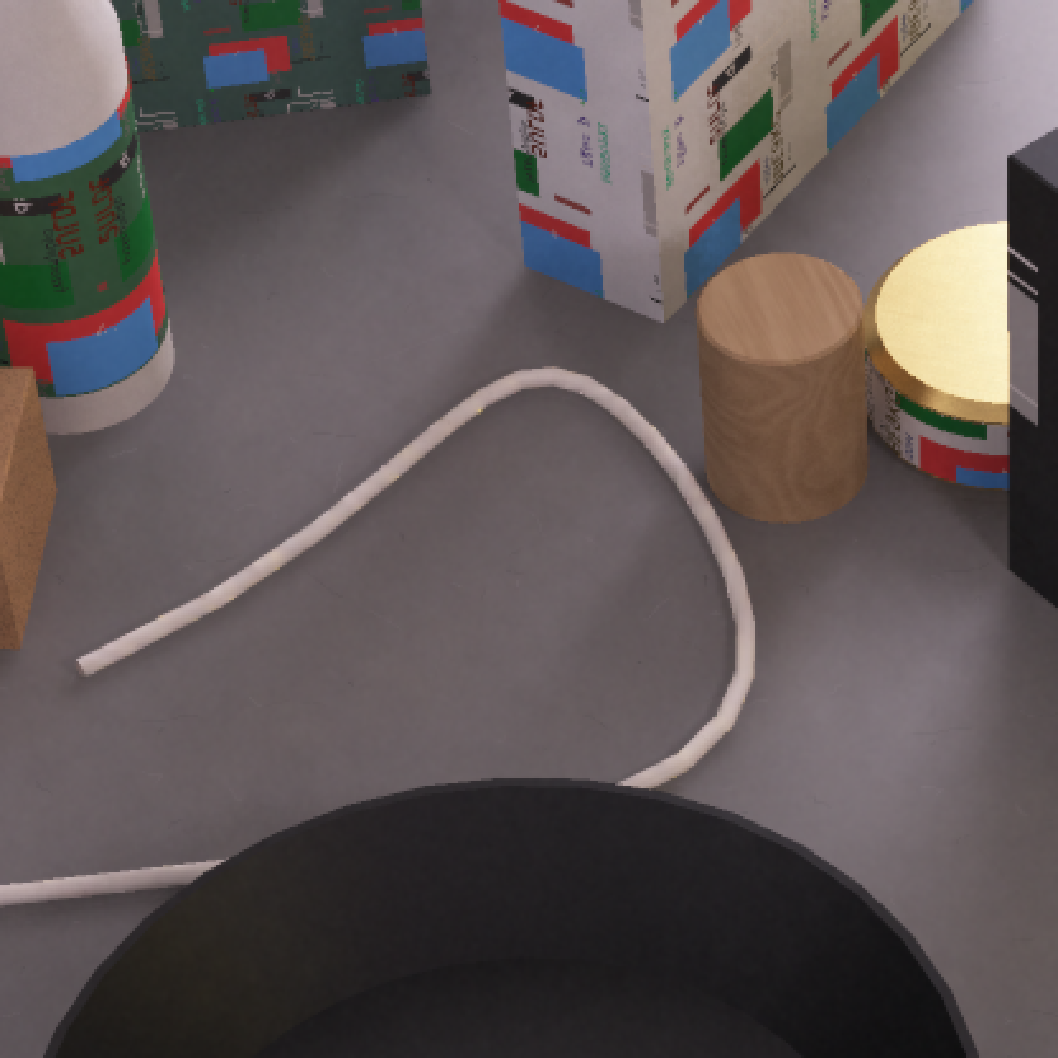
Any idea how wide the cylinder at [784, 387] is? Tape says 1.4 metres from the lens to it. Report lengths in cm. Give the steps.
Distance from the camera: about 140.0 cm (your figure)
Endpoints: (702, 390), (862, 385)
Apparent span = sqrt((862 - 702)^2 + (390 - 385)^2) = 160 px
Focal length: about 4960 px
Actual span = distance from the camera * apparent span / focal length = 140.0 * 160 / 4960 = 4.5 cm
